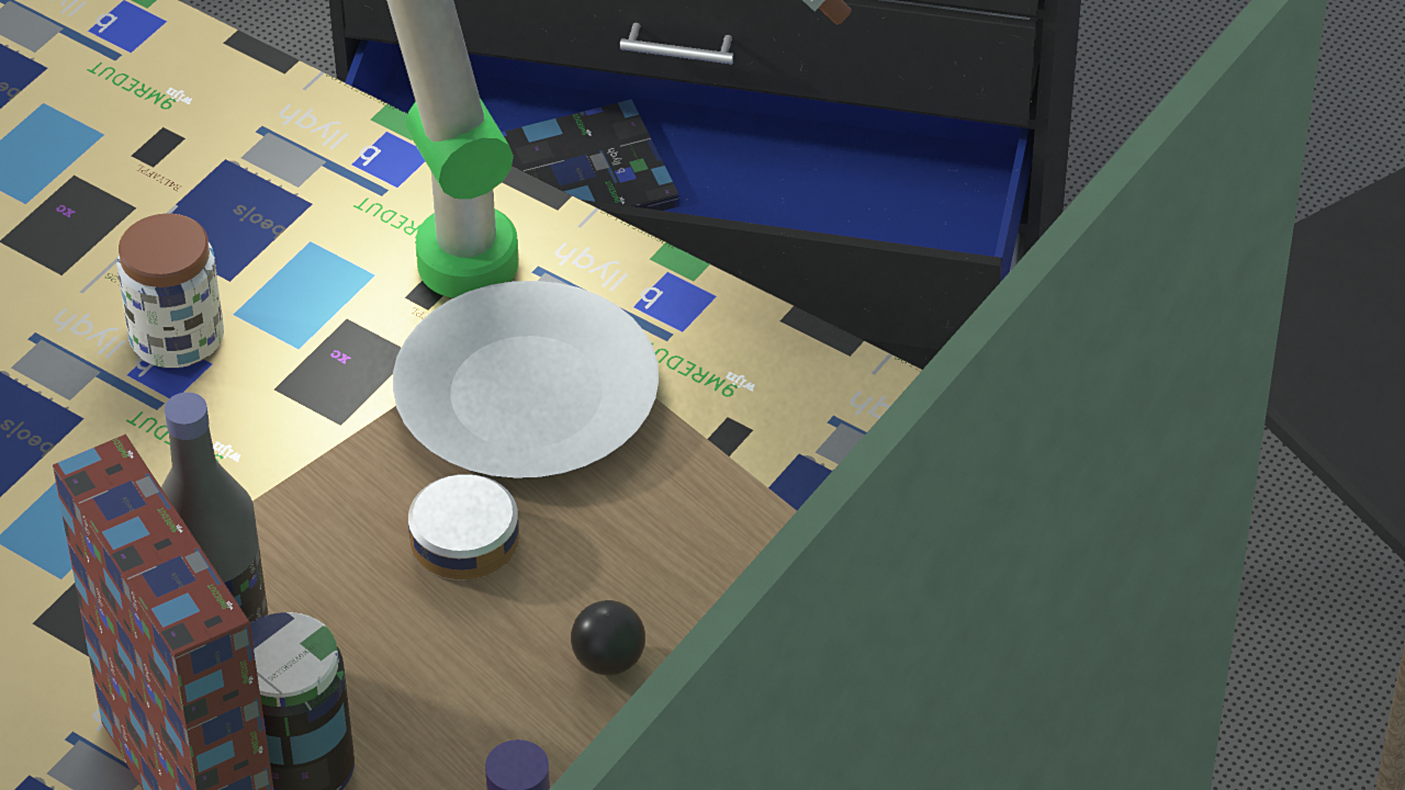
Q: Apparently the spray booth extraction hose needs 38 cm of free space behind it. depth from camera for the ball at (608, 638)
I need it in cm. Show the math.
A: Physical span ≈ 5.5 cm
Endpoints: (571, 638), (644, 638)
Span in pixels = 644 - 571 = 73 px
Focal length ≈ 4040 px
Distance from the camera = focal length · physical span / span in pixels = 4040 · 5.5 / 73 = 304.4 cm
